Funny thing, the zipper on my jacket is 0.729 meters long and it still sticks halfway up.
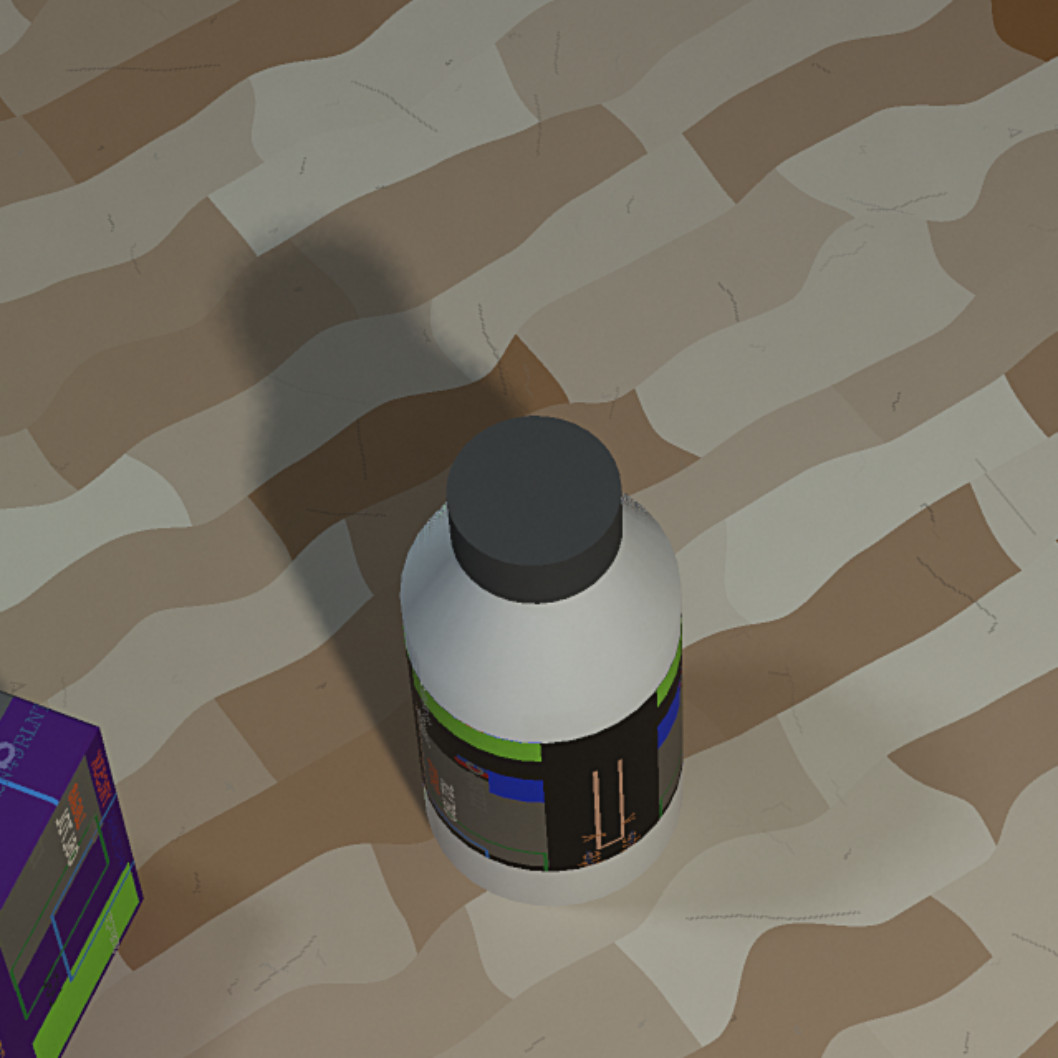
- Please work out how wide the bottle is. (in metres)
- approx. 0.049 meters
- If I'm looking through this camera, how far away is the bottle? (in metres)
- approx. 0.736 meters
